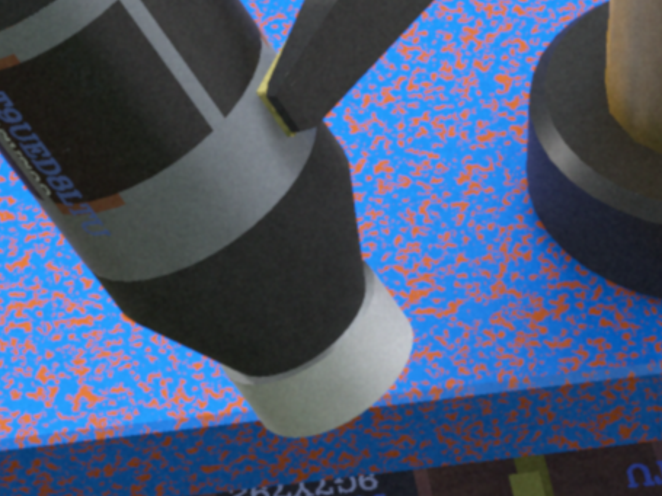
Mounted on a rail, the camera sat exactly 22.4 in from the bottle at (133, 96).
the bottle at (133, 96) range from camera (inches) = 22.4
